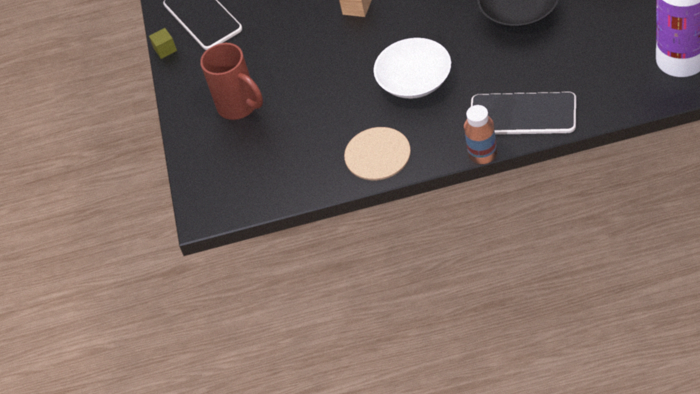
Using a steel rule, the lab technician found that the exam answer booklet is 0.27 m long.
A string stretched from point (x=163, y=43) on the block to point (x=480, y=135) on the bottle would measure 0.59 m.
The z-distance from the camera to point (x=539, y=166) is 2.96 m.
